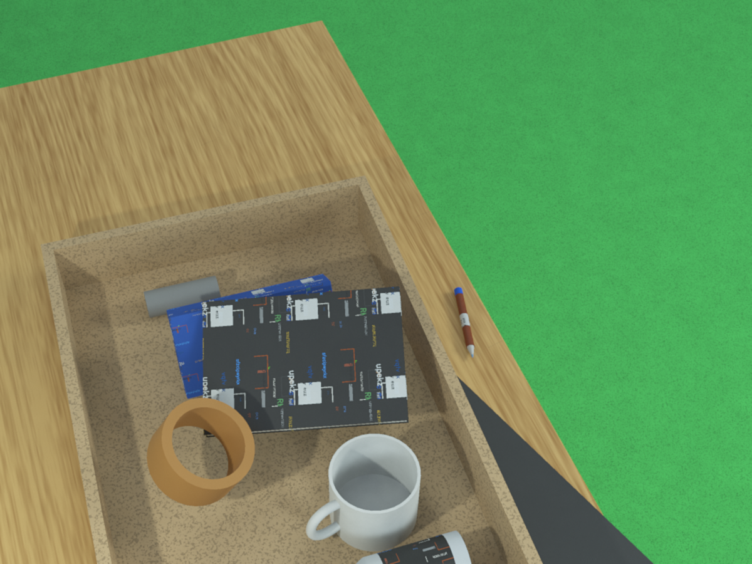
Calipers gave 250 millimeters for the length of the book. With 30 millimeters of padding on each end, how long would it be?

310 millimeters

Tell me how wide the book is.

Approximately 171 millimeters

